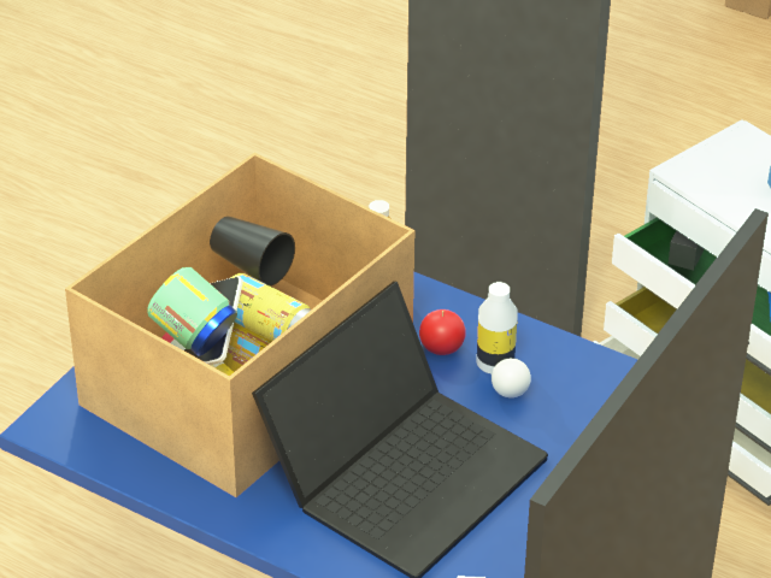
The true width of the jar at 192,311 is 0.11 m.
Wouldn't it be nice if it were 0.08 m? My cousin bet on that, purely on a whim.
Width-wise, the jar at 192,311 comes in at 0.11 m.
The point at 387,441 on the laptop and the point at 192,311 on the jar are 0.35 m apart.
